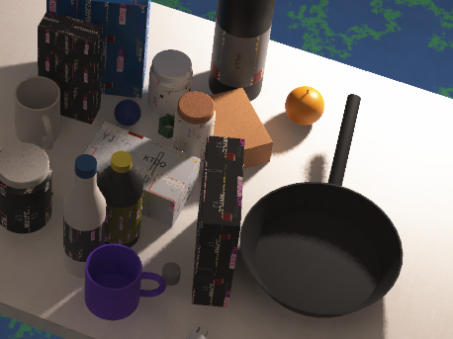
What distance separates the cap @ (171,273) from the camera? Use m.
Approximately 2.18 meters.
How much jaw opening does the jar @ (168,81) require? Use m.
Approximately 0.07 meters.
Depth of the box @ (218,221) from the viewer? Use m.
Approximately 2.02 meters.
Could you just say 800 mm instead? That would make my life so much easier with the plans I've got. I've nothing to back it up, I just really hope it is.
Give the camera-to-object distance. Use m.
Approximately 2.02 meters.
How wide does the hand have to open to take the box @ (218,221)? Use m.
Approximately 0.06 meters.
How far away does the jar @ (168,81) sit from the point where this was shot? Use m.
Approximately 2.34 meters.
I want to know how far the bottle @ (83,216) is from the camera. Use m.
Approximately 2.08 meters.
